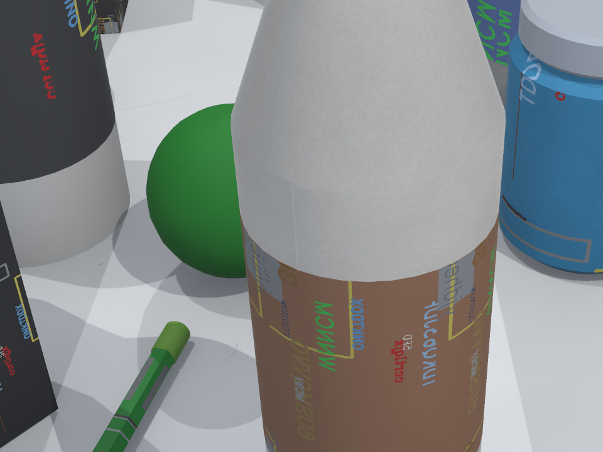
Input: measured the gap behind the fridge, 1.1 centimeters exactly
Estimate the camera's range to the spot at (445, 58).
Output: 20.4 centimeters
